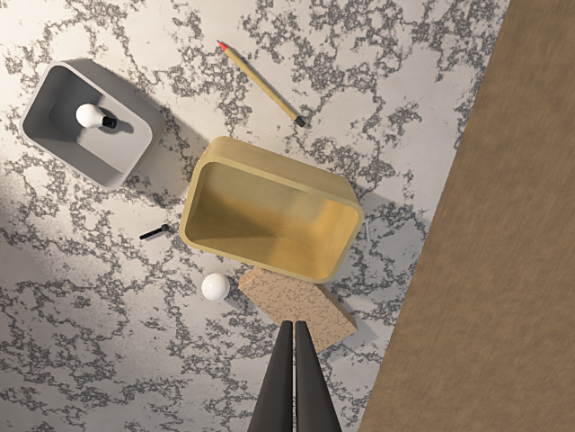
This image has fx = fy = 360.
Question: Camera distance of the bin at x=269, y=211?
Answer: 47.8cm

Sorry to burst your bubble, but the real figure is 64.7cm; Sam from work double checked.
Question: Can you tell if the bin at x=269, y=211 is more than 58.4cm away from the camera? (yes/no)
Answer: Yes

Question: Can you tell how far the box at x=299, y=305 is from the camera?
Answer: 71cm

